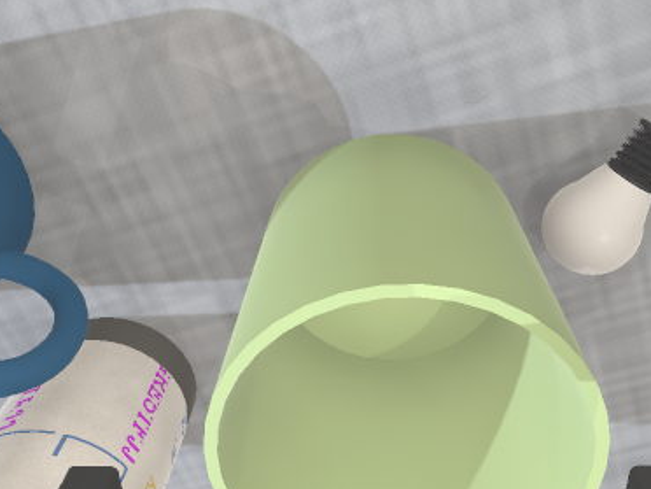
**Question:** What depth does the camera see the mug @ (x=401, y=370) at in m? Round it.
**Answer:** 0.25 m.

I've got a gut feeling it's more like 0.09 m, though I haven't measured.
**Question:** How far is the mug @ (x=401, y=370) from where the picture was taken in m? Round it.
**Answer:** 0.25 m.

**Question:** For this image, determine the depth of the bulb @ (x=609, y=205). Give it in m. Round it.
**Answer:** 0.2 m.

